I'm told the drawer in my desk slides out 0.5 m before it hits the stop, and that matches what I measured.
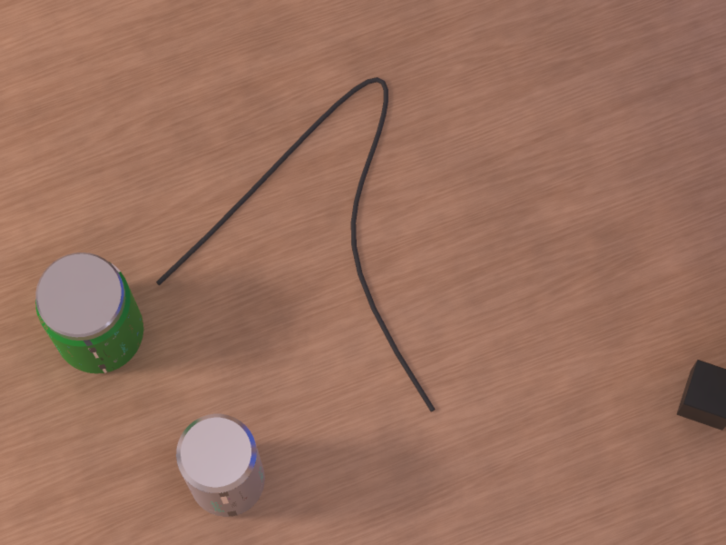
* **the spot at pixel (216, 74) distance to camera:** 1.8 m
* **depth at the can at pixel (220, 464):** 1.6 m
